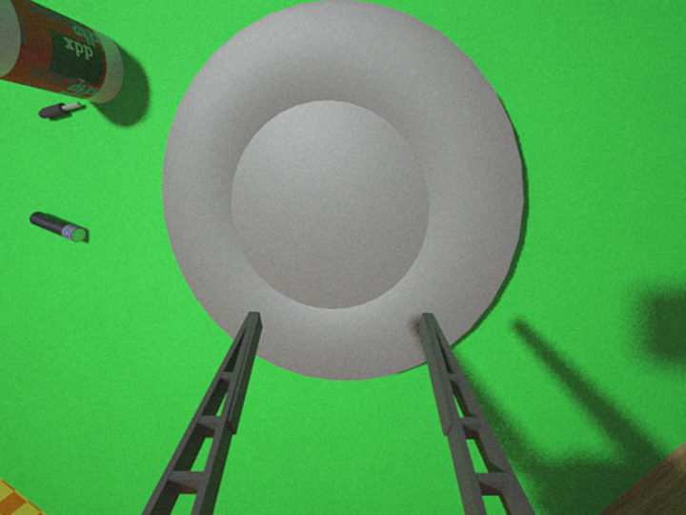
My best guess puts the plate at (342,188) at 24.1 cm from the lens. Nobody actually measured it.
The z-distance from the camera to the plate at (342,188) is 24.5 cm.
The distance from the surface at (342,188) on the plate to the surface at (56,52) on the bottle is 21.1 cm.
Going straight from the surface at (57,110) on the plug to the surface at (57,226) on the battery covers 10.1 cm.
